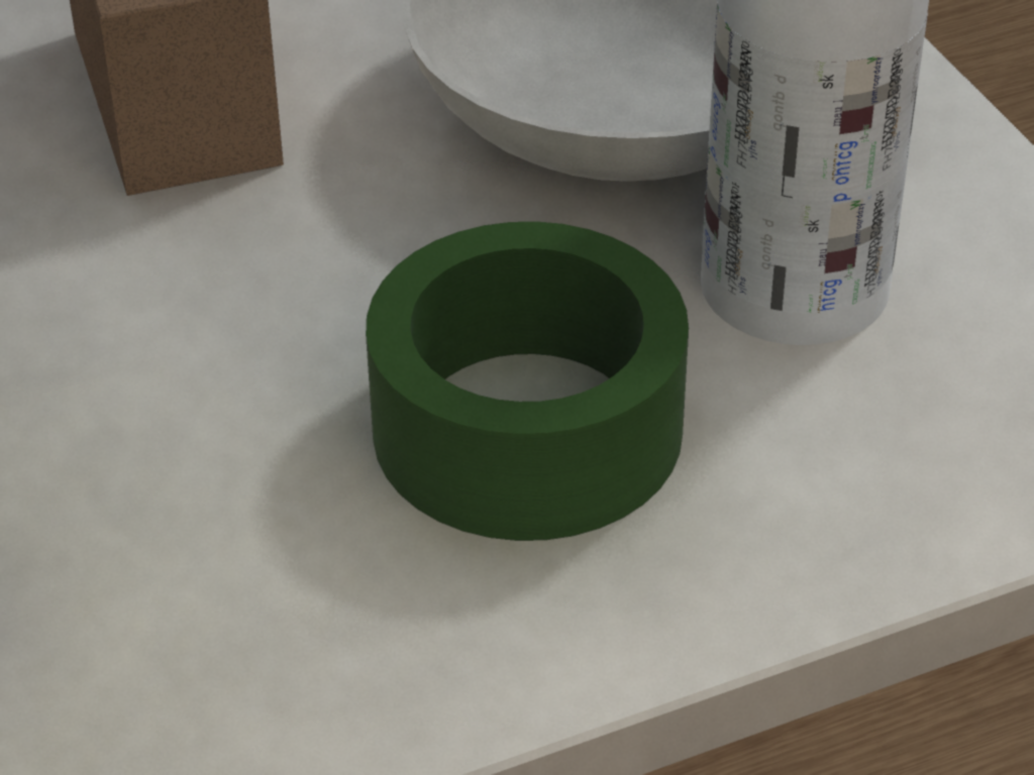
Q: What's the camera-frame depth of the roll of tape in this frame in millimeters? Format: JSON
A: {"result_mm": 716}
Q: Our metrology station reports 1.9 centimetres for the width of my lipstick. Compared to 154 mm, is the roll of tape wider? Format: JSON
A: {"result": false}
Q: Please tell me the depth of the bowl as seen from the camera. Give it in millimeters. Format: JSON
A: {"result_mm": 927}
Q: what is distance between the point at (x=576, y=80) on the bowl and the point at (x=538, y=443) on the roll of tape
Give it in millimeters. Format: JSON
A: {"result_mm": 254}
